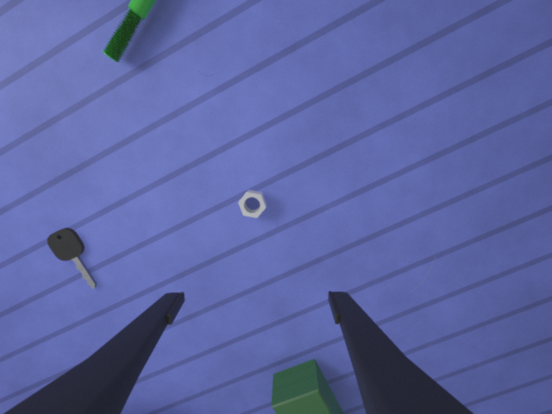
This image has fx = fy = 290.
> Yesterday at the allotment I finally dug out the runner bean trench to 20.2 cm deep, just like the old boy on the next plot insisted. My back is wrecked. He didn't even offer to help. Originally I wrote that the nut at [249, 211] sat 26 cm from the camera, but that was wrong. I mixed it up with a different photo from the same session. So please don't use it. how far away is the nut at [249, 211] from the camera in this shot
approx. 23.3 cm
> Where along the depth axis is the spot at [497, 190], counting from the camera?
approx. 22.9 cm
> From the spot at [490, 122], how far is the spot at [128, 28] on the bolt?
approx. 26.8 cm
